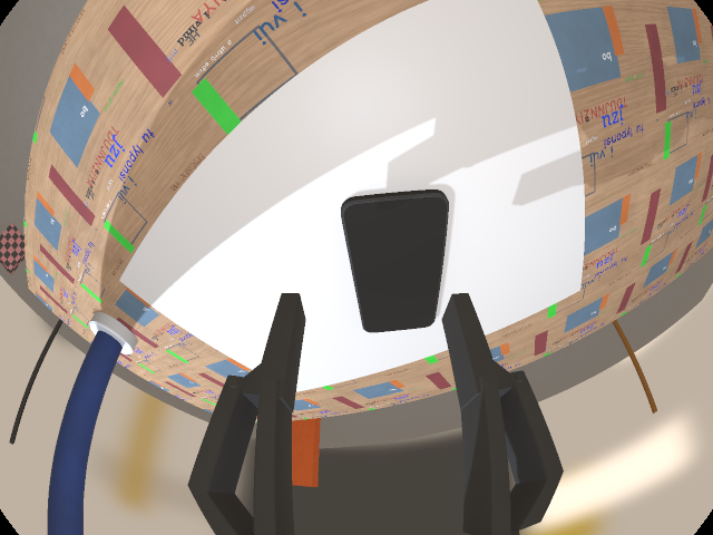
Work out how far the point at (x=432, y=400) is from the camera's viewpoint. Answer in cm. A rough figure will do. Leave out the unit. 242
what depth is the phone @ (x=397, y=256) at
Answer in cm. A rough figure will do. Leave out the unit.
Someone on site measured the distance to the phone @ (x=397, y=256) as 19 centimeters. 19
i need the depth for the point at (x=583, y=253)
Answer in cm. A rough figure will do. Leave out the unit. 20
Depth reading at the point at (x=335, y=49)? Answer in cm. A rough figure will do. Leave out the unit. 10
